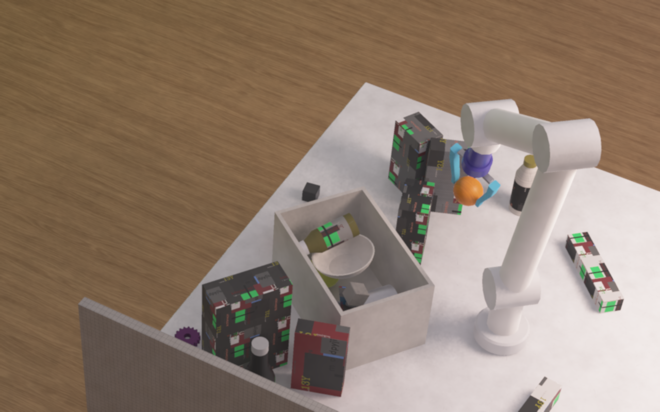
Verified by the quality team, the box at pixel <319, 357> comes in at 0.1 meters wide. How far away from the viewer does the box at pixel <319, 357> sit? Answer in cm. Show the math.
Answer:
Physical size ≈ 10.0 cm (your figure)
Edges: (293, 354), (346, 360)
Apparent size = √((346 - 293)² + (360 - 354)²) = 53 px
Focal length ≈ 1420 px
Distance = focal length · physical size / apparent size = 1420 · 10.0 / 53 = 267.9 cm
